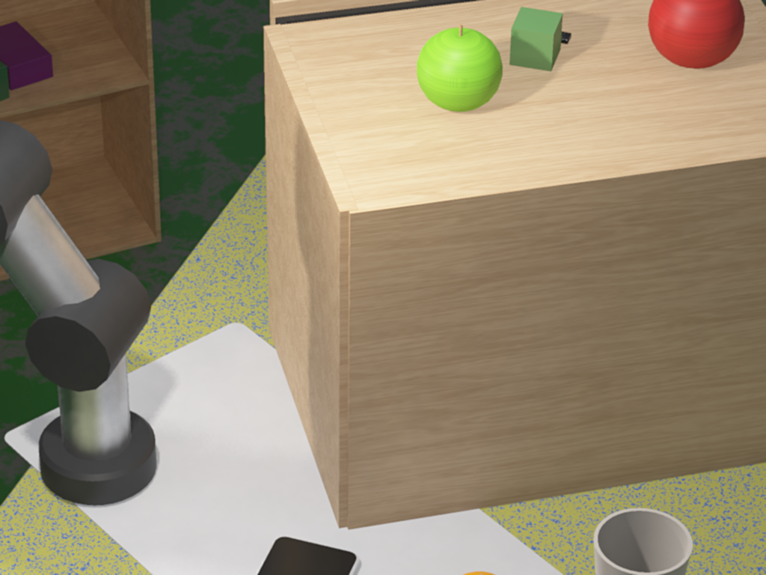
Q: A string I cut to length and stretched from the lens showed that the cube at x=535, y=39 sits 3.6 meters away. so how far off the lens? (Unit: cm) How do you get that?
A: Distance from the camera ≈ 360.0 cm (given)
Answer: 360.0 cm
